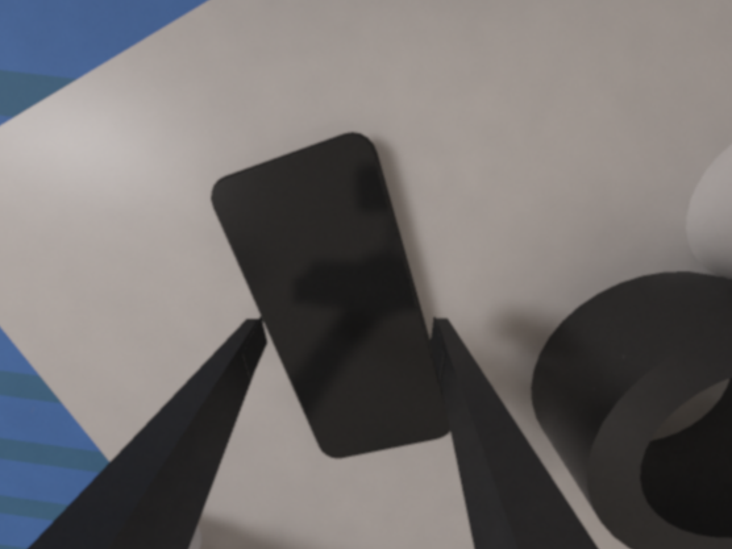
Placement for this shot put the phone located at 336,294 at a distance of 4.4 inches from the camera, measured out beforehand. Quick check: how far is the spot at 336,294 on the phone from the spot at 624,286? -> About 4 inches
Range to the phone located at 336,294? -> 4.4 inches
